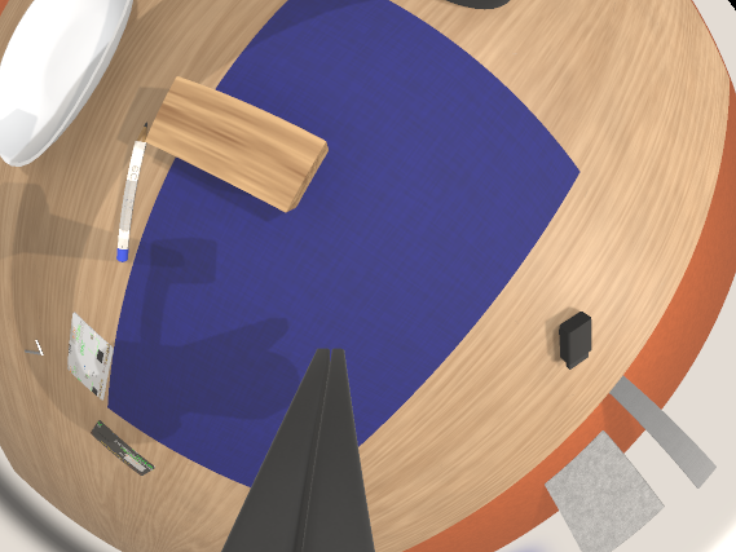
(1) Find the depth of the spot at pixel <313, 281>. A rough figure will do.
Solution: 17 centimetres
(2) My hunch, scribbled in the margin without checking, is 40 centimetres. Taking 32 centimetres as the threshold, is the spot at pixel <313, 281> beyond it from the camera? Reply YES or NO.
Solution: NO
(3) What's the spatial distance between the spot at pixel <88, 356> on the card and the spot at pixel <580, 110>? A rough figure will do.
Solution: 45 centimetres
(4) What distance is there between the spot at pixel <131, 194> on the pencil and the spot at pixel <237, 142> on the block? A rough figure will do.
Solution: 9 centimetres
